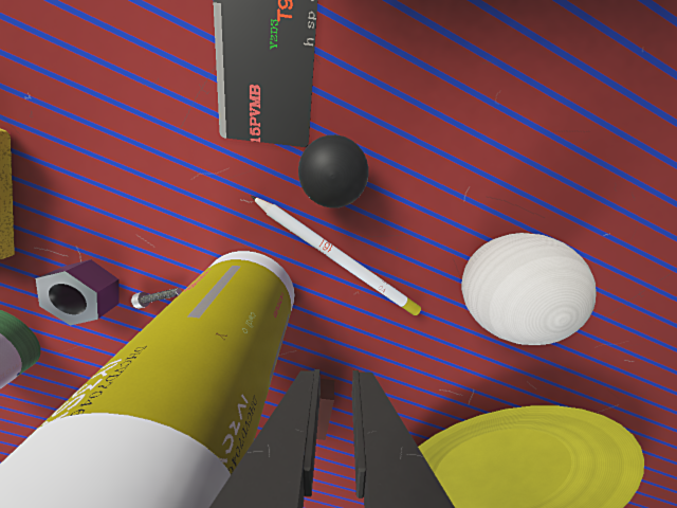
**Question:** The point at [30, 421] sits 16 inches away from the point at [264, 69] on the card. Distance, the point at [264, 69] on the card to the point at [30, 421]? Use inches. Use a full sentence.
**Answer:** The straight-line distance between the point at [264, 69] on the card and the point at [30, 421] is 16 inches.

